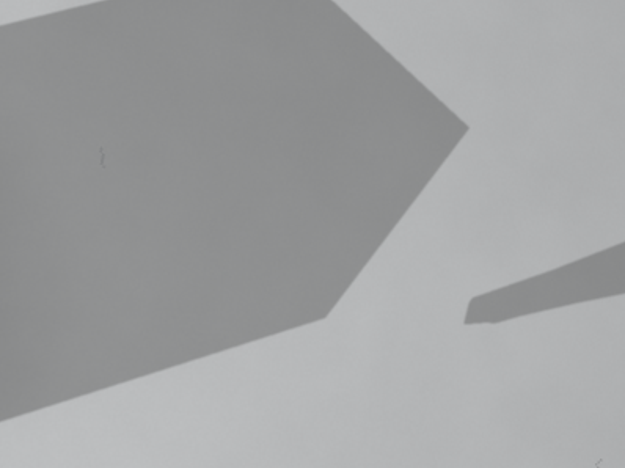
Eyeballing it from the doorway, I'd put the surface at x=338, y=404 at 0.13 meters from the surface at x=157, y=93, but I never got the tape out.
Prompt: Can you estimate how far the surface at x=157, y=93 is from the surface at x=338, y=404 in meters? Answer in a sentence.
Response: The Euclidean distance from the surface at x=338, y=404 to the surface at x=157, y=93 measures 0.085 meters.

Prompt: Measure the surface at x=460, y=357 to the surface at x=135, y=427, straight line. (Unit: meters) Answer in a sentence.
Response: The vector from the surface at x=460, y=357 to the surface at x=135, y=427 has a length of 0.083 meters.

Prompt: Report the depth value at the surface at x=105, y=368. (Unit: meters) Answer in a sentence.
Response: The surface at x=105, y=368 has a depth from the camera of 0.202 meters.

